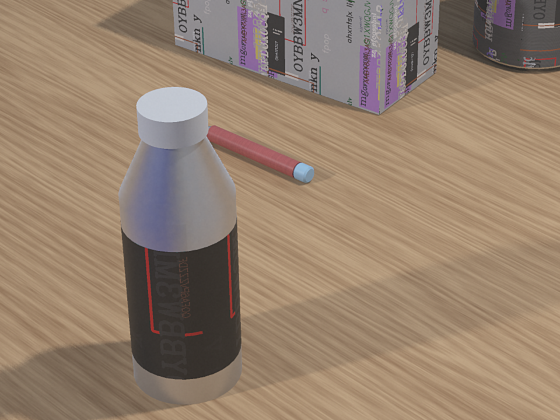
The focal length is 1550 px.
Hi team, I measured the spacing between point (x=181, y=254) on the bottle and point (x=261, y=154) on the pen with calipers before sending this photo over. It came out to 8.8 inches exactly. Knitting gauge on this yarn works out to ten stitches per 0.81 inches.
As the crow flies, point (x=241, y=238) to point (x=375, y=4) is 6.6 inches.
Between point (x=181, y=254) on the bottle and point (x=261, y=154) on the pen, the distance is 8.8 inches.
